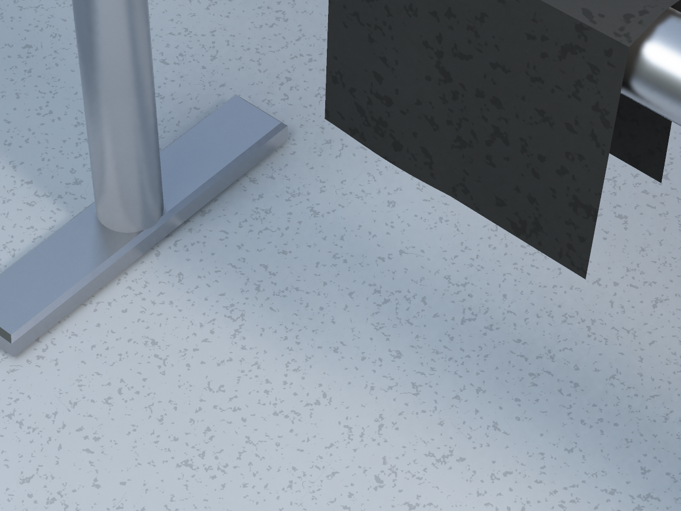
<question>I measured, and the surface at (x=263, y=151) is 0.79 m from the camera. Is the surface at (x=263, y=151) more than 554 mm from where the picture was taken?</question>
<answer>Yes.</answer>
